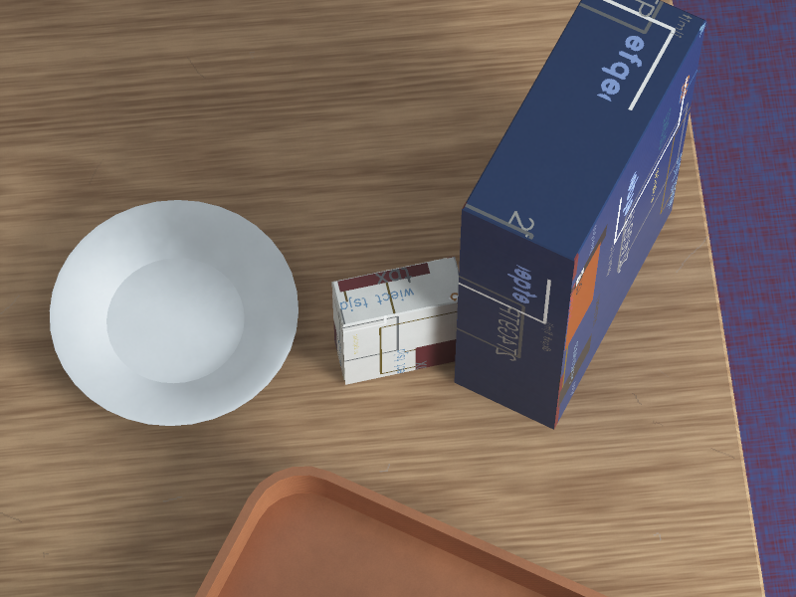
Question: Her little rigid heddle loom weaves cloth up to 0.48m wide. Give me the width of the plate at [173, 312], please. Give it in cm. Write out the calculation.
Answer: Depth ≈ 170.2 cm
Edges: (50, 312), (298, 312)
Span in the image = 298 - 50 = 248 px
Focal length ≈ 3000 px
Real span = depth * span in the image / focal length = 170.2 * 248 / 3000 = 14.1 cm
